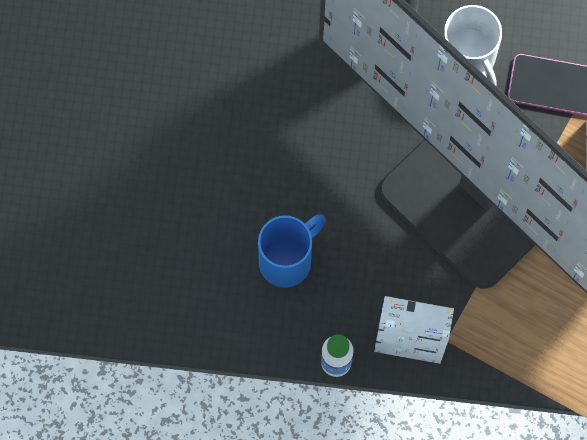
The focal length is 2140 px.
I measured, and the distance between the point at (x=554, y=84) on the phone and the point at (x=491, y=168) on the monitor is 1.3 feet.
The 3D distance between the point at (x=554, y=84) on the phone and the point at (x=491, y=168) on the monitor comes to 1.3 feet.
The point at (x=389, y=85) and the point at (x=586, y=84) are 1.4 feet apart.
